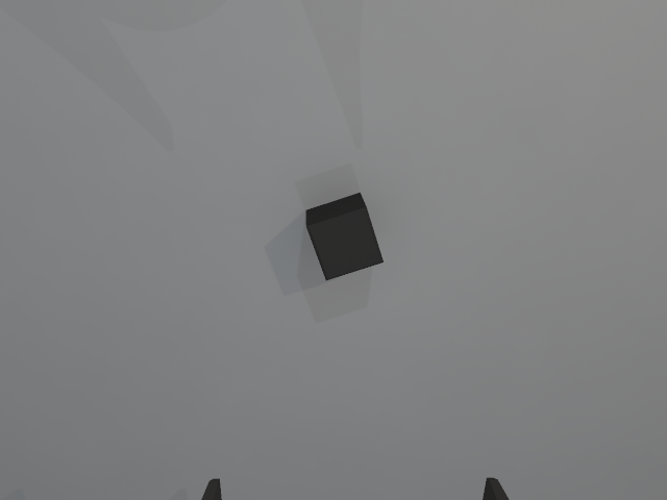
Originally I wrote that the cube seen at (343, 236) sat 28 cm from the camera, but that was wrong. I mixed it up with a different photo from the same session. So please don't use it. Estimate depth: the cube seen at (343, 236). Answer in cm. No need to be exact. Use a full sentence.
Seen from the camera, the cube seen at (343, 236) lies at a depth of 23 cm.

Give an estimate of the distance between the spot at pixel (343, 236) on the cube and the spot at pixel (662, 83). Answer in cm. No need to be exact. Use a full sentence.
The spot at pixel (343, 236) on the cube and the spot at pixel (662, 83) are 18 cm apart.

